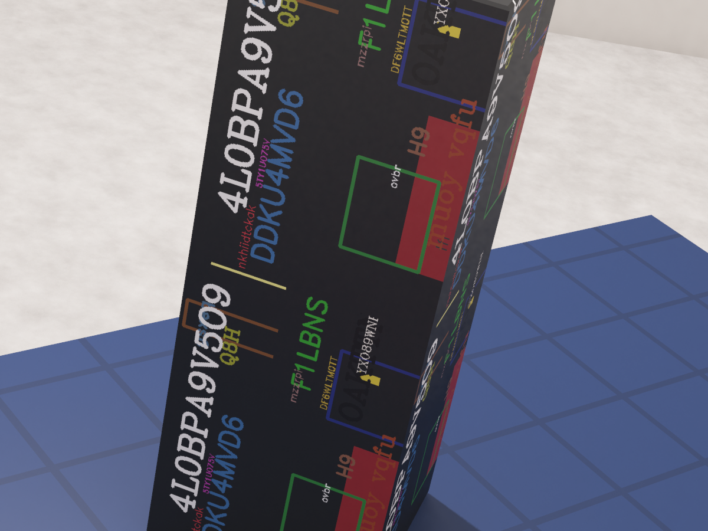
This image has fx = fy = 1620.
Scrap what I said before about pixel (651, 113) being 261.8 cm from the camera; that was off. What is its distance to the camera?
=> 300.9 cm
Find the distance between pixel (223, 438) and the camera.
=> 45 cm
